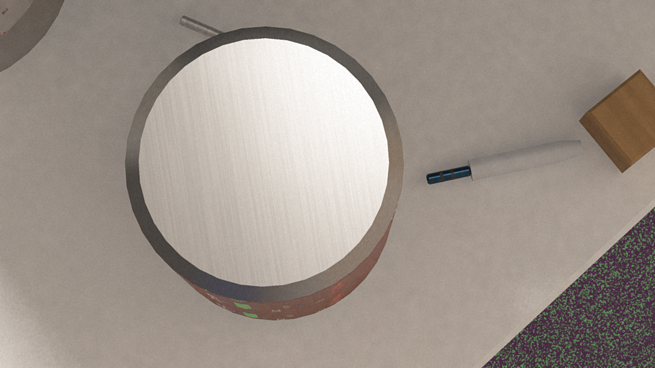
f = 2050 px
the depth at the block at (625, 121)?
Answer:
Around 63.1 cm.
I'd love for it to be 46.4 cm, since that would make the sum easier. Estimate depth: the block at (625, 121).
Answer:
The camera is 63.1 cm from the block at (625, 121).
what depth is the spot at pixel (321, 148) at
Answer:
It's about 54.1 cm away.
